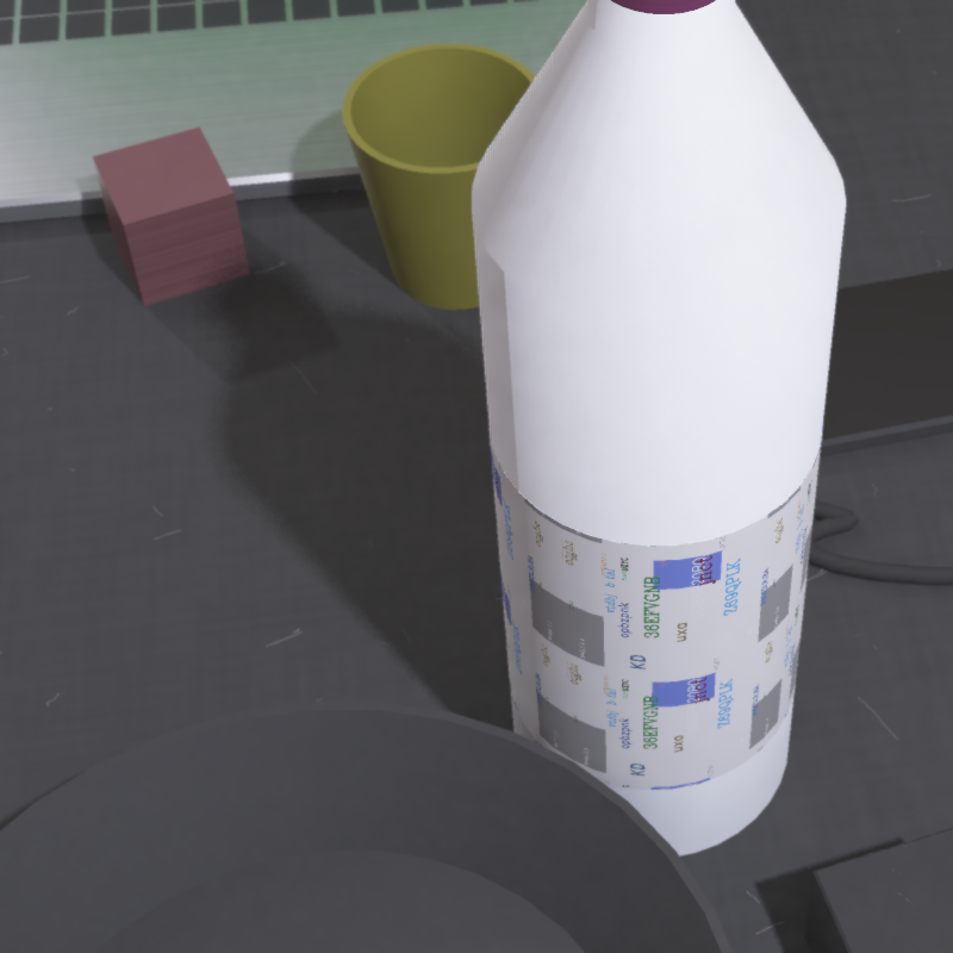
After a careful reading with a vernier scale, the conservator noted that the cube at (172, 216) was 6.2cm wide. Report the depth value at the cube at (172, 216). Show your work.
Physical size ≈ 6.2 cm (from the question)
Endpoints: (112, 233), (235, 199)
Apparent size = √((235 - 112)² + (233 - 199)²) = 128 px
Focal length ≈ 2020 px
Depth = focal length × physical size / apparent size = 2020 × 6.2 / 128 = 97.8 cm
